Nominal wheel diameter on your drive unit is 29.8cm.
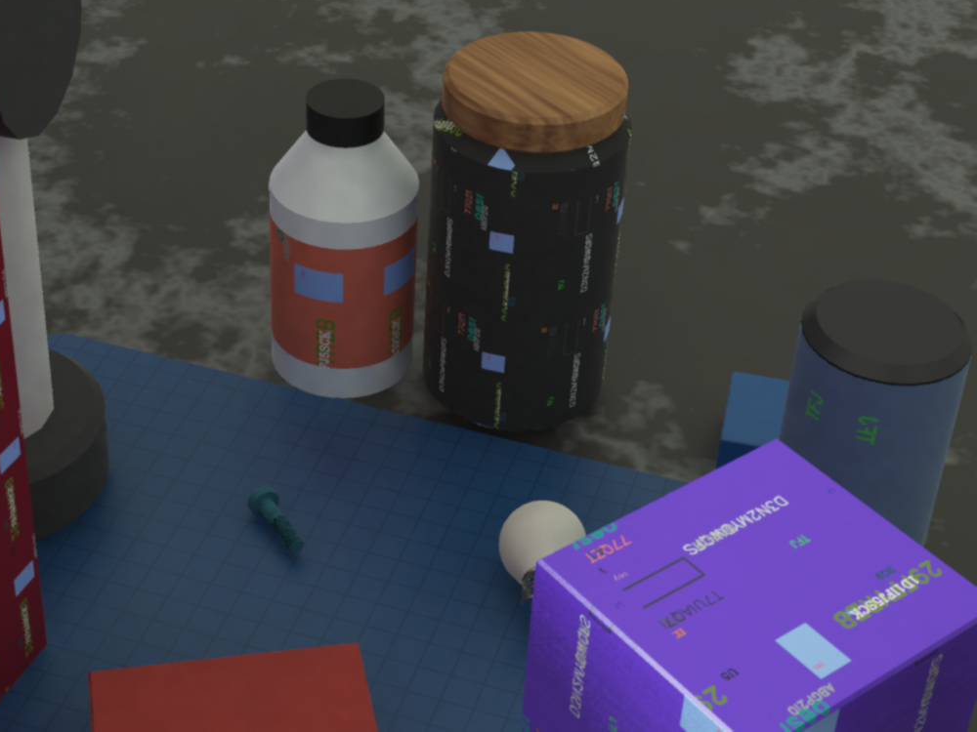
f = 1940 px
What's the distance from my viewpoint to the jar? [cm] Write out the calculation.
Real span ≈ 15.4 cm
Edges: (518, 430), (536, 32)
Span in the image = √((536 − 518)² + (430 − 32)²) = 398 px
Depth = focal length × real span ÷ span in the image = 1940 × 15.4 ÷ 398 = 75.1 cm
